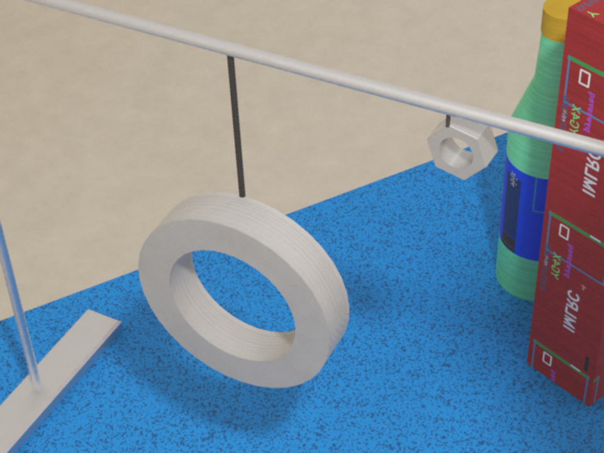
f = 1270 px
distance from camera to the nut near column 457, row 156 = 573 mm.
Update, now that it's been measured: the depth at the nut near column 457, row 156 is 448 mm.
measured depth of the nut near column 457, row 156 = 448 mm.
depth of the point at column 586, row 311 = 632 mm.
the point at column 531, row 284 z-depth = 721 mm.
